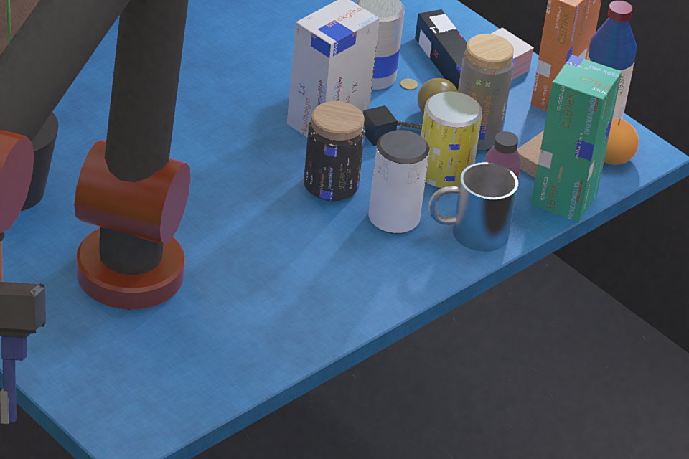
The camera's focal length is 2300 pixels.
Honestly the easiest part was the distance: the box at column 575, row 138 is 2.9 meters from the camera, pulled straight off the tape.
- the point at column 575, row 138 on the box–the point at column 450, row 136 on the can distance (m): 0.16
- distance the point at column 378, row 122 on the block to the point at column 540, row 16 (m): 0.7
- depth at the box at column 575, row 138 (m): 2.9
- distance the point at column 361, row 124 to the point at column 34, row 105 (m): 0.66
